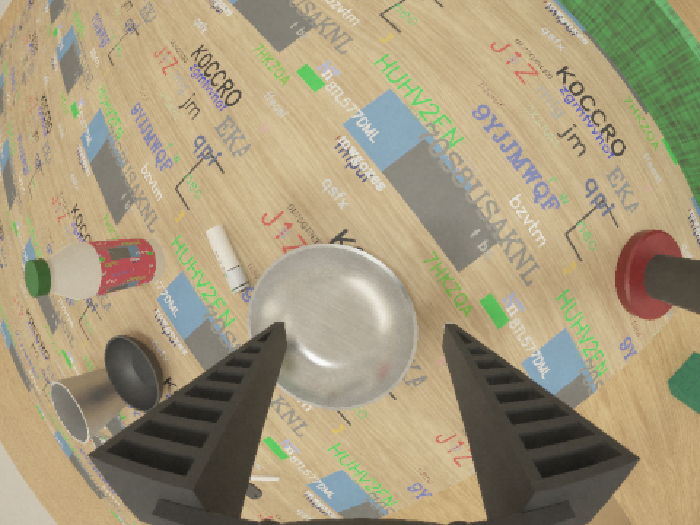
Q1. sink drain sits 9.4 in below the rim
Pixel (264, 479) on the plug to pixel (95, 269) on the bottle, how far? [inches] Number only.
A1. 11.5

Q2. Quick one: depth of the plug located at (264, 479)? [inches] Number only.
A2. 12.8

